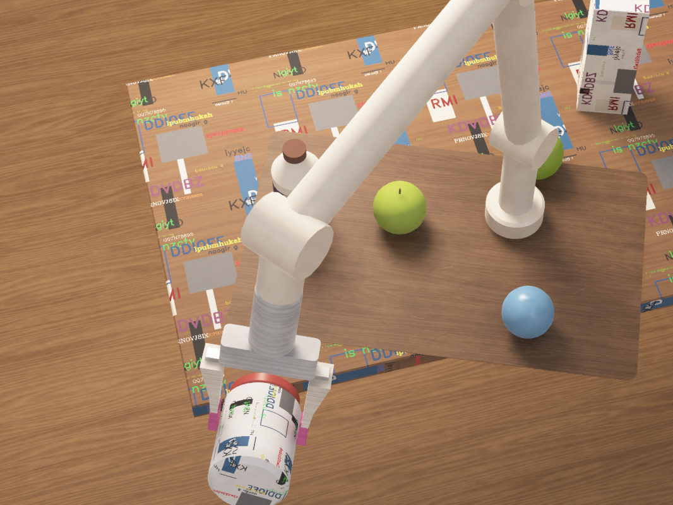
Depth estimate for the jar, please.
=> The distance from the camera to the jar is 1.46 metres.
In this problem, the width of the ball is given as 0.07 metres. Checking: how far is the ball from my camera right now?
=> The ball sits 1.85 metres from the camera.
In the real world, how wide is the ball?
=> The span of the ball from edge to edge is 0.07 metres.
